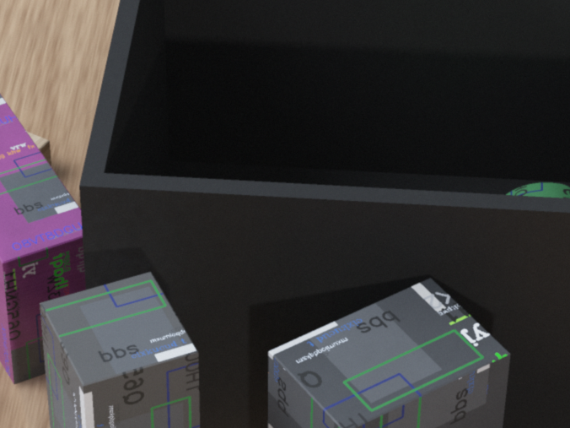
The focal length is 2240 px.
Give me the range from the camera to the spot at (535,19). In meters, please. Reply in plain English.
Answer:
Estimated at 1.47 m.
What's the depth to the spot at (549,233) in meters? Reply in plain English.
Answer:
About 1.21 m from the camera.
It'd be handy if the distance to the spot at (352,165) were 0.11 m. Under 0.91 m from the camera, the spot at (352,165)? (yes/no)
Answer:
no
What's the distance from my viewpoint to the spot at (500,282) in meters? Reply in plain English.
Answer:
It's 1.23 m away.
